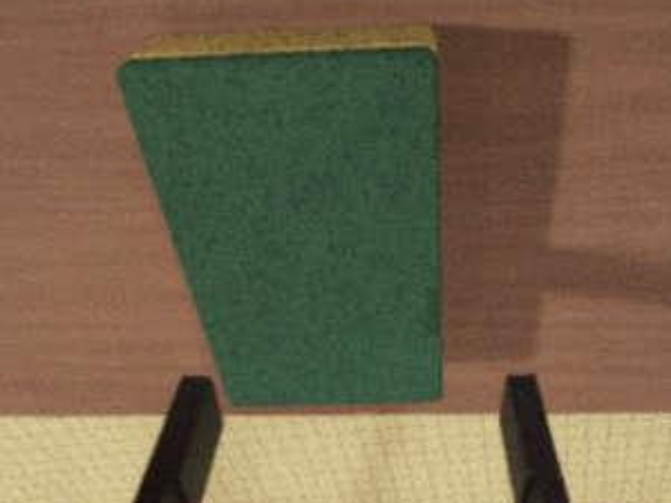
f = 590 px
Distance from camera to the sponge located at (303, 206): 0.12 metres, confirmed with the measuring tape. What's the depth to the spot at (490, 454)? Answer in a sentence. The depth is 0.187 metres.
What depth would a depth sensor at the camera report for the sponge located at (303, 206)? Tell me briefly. 0.12 metres from the camera.
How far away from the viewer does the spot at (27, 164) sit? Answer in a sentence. The depth is 0.147 metres.
